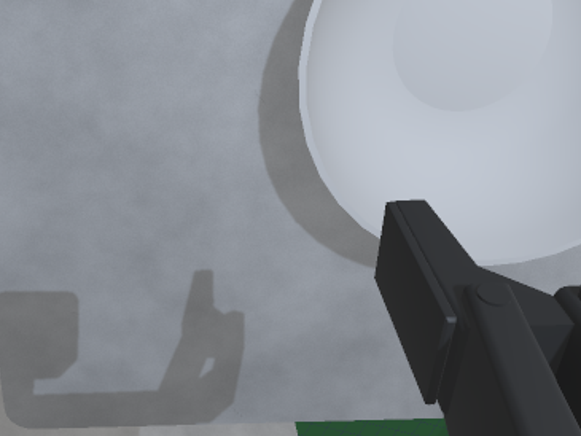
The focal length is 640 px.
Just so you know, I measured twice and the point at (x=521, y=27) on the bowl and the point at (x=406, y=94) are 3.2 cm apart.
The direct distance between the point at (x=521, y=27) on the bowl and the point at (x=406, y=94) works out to 3.2 cm.
